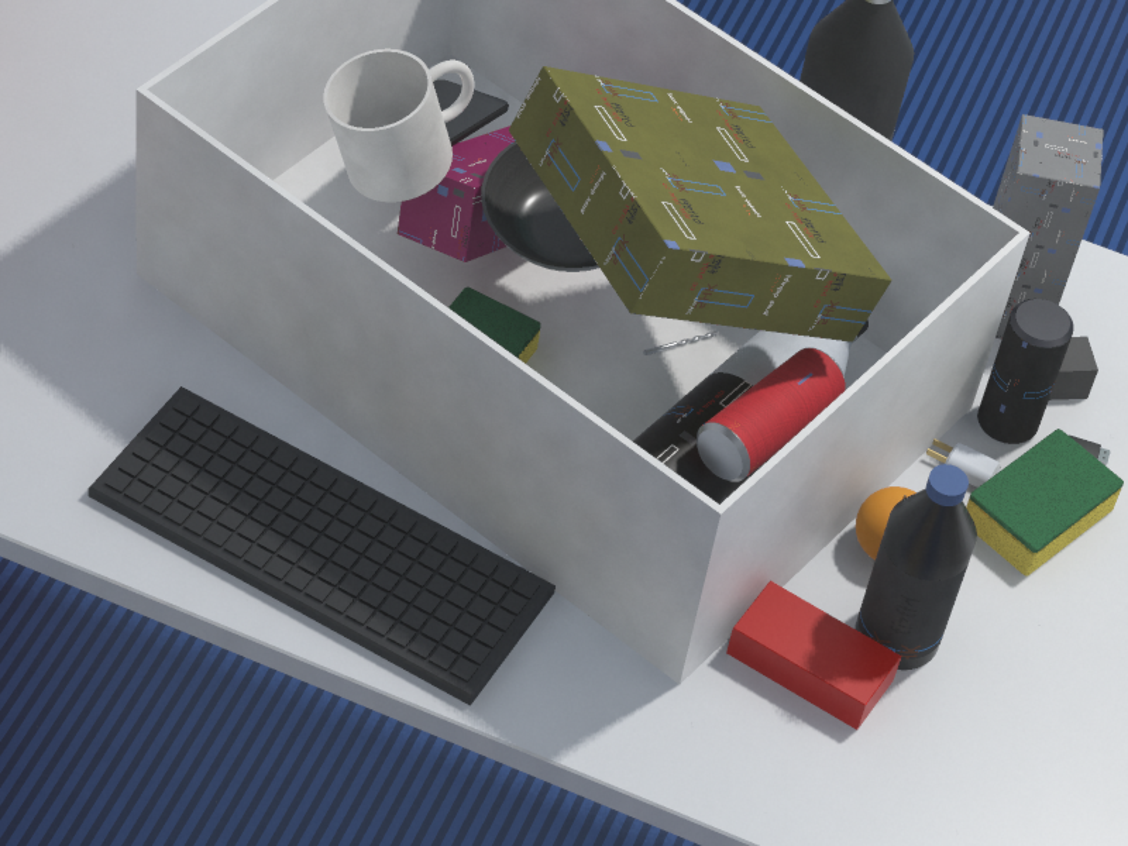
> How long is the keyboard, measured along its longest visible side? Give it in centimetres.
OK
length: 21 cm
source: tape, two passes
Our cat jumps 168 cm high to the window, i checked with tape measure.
21 cm
